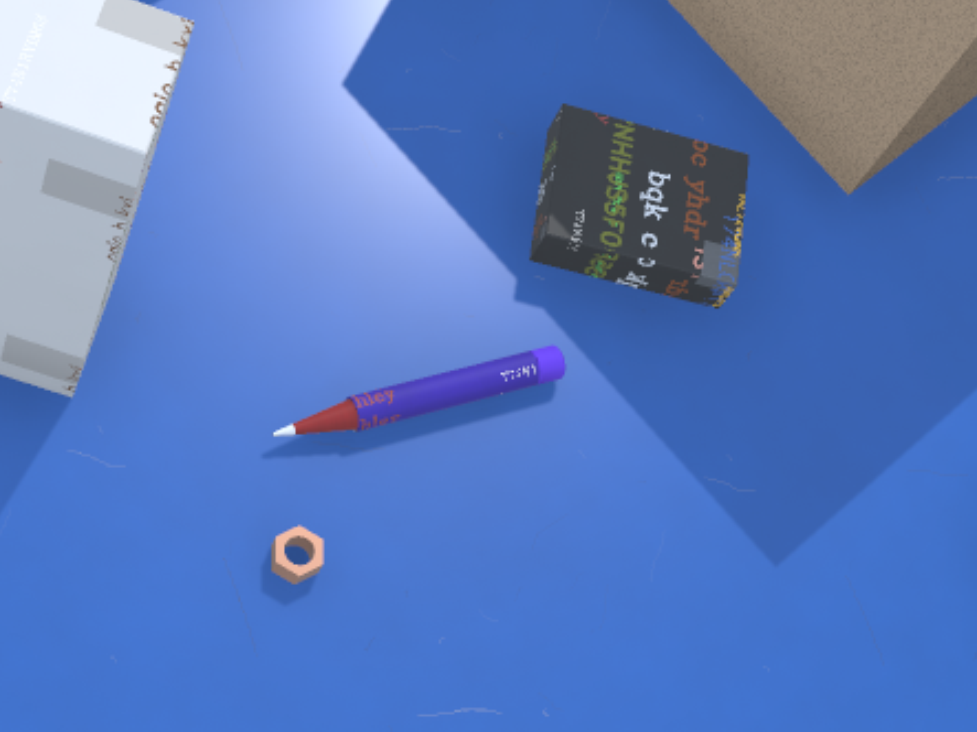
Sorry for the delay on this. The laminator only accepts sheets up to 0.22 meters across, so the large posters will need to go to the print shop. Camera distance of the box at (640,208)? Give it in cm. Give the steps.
Real size ≈ 9.5 cm
Endpoints: (542, 180), (742, 232)
Size in pixels = √((742 - 542)² + (232 - 180)²) = 207 px
Focal length ≈ 2440 px
Distance from the camera = focal length · real size / size in pixels = 2440 · 9.5 / 207 = 112.0 cm
